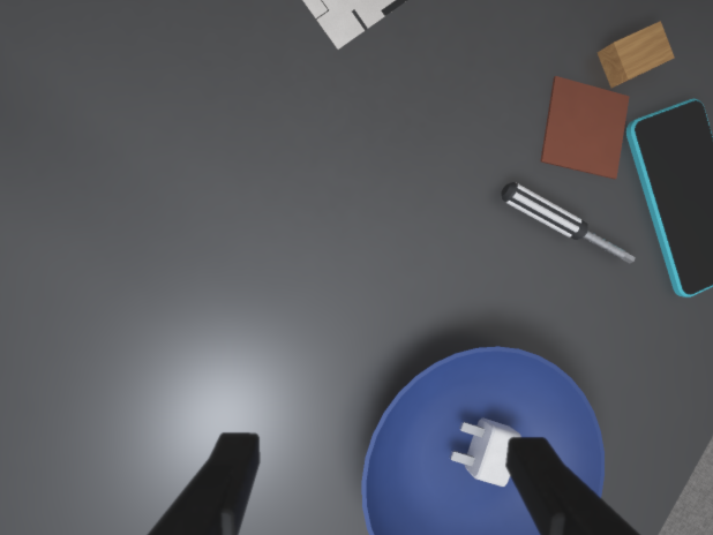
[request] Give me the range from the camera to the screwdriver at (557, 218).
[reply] 347 mm.
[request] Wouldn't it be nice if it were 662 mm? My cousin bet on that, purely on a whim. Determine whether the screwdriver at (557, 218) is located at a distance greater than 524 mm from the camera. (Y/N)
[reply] N.
